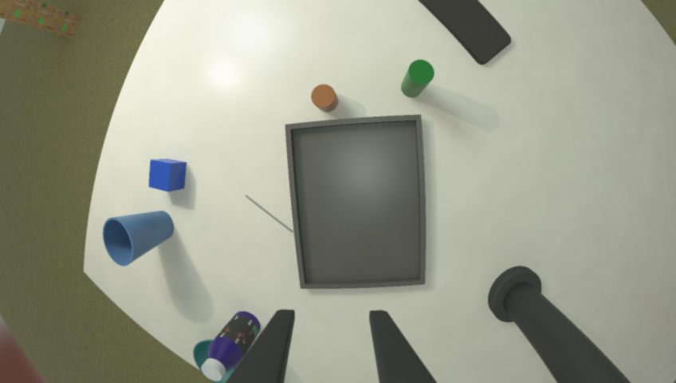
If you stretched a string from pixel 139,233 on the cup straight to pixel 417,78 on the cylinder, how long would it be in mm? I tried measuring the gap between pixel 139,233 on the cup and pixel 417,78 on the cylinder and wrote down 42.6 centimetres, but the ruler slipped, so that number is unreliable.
Around 395 mm.

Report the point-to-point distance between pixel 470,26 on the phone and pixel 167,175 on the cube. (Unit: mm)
471 mm or so.

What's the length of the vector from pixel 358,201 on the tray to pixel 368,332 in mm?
It comes to 204 mm.

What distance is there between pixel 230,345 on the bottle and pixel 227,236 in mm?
Roughly 158 mm.

